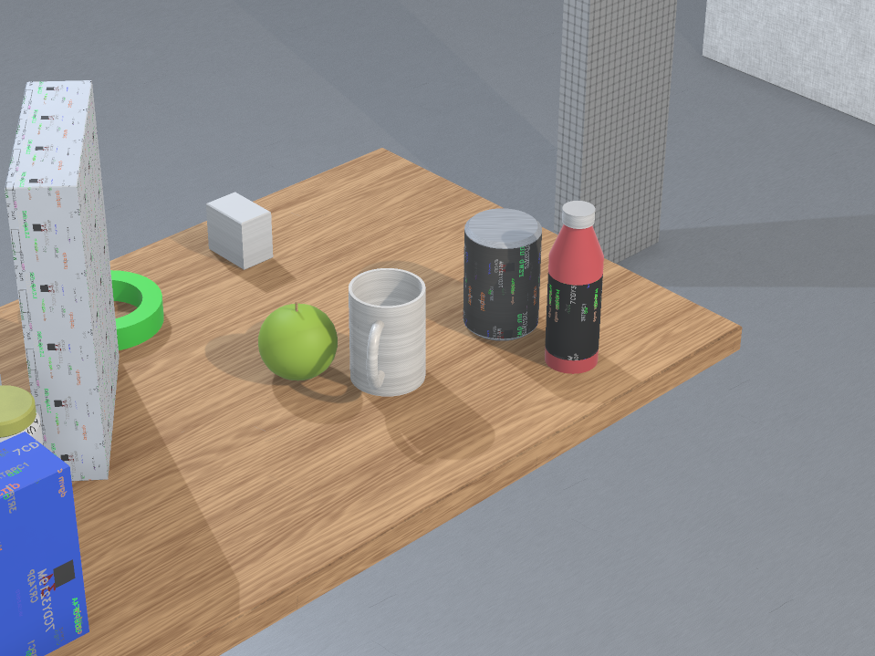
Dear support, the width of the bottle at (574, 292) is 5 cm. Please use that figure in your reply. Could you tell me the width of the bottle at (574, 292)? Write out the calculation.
True span = 5.0 cm (as stated)
No estimate is needed, so the answer is 5.0 cm.
